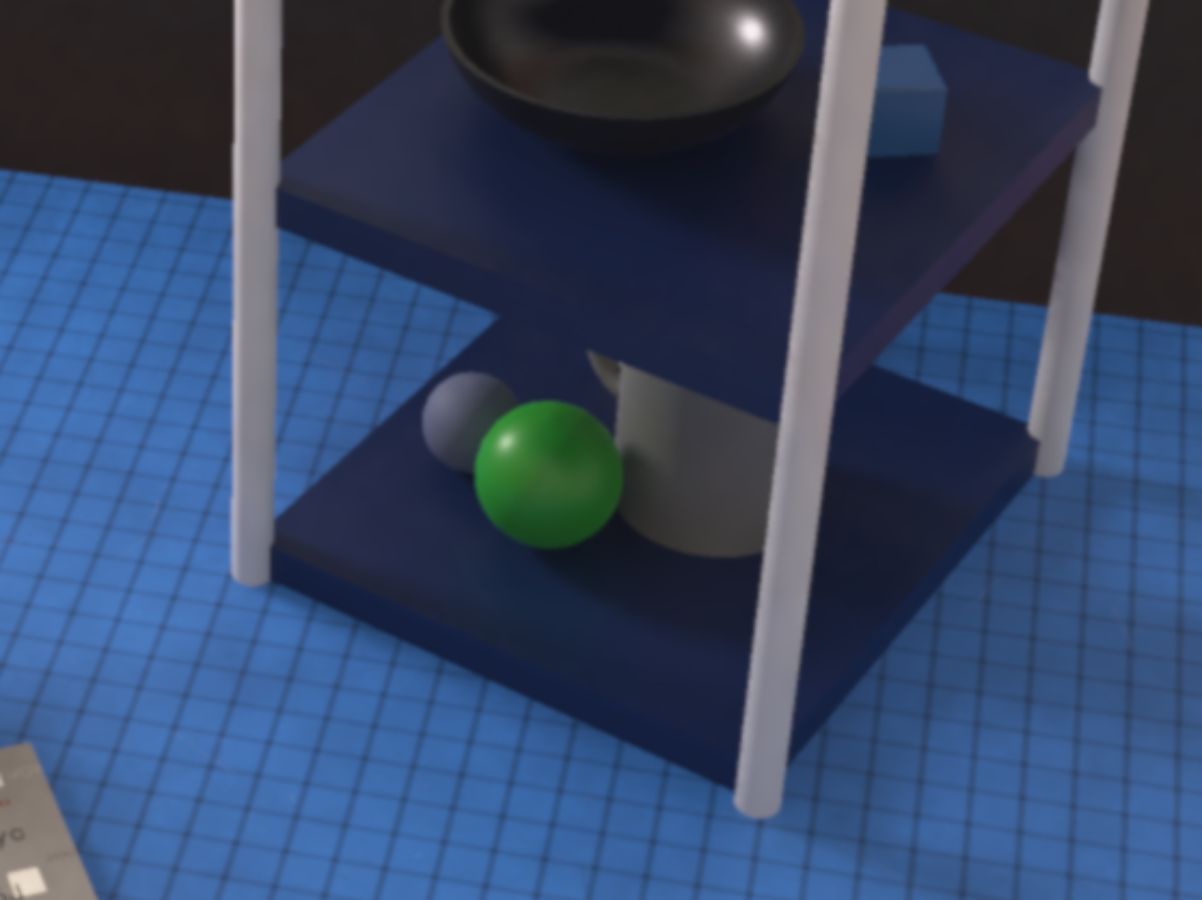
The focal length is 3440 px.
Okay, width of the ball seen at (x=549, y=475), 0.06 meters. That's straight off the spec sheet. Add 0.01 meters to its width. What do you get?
0.07 meters.
